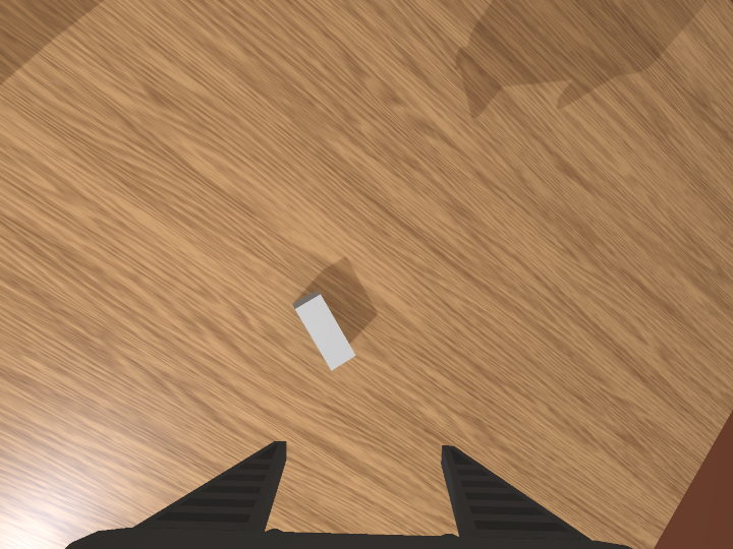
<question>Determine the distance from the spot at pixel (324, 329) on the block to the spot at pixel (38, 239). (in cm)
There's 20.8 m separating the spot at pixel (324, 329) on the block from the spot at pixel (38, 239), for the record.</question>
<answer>That 20.8 m doesn't fit this picture. I'd estimate 20.8 cm.</answer>
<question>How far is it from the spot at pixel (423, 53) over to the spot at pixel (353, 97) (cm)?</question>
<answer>7.3 cm</answer>
